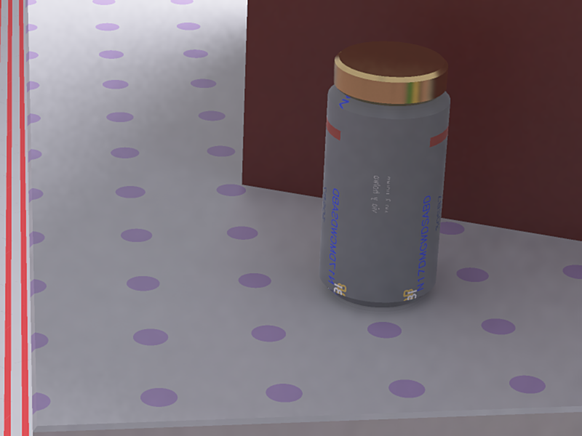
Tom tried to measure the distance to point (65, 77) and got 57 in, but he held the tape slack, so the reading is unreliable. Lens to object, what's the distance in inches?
48 in
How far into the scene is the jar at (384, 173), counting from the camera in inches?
36 in
